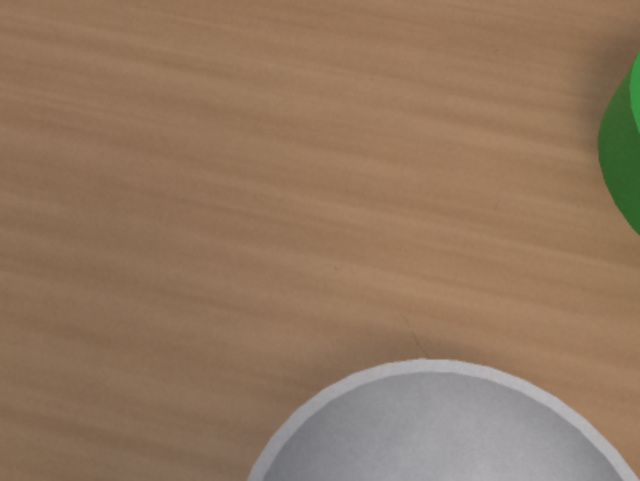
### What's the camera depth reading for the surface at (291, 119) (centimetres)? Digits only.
24.2

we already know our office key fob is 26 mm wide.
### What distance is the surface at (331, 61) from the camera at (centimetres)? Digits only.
25.5

